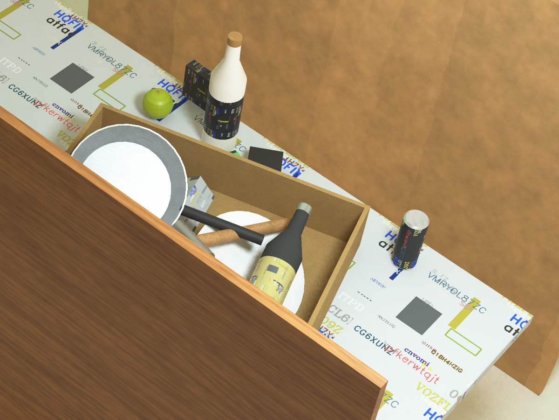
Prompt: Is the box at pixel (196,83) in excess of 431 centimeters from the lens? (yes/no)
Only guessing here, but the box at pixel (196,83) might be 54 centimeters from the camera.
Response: no

